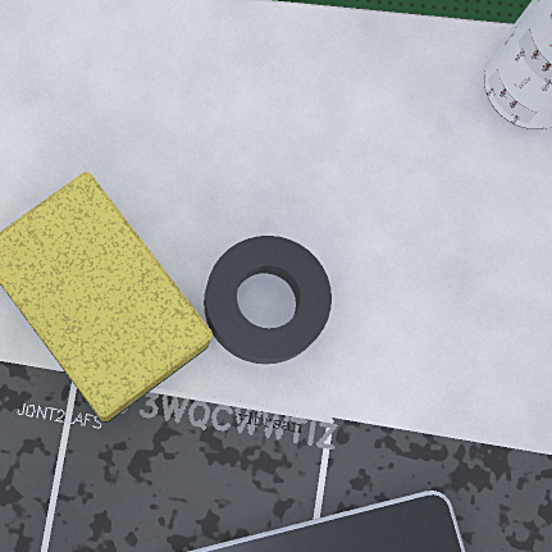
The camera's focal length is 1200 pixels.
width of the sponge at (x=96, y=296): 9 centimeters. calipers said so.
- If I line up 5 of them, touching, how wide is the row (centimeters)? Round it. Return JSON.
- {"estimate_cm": 45}
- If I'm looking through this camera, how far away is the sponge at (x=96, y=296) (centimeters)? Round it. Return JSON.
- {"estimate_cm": 78}
